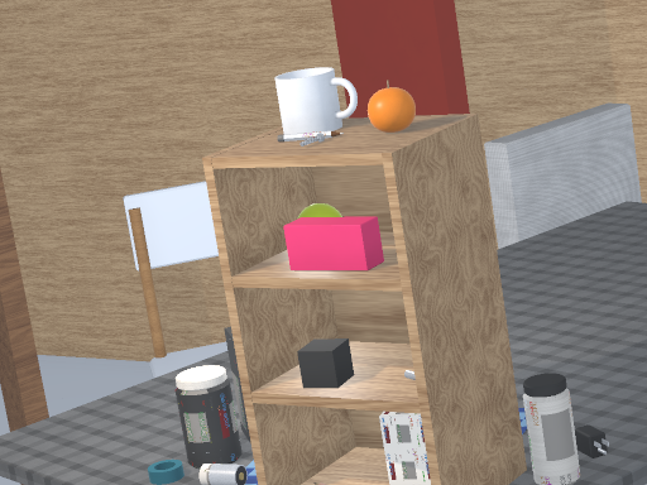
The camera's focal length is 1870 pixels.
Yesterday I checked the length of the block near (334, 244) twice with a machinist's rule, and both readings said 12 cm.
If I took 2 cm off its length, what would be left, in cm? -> 10 cm
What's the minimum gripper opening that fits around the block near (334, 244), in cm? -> about 6 cm
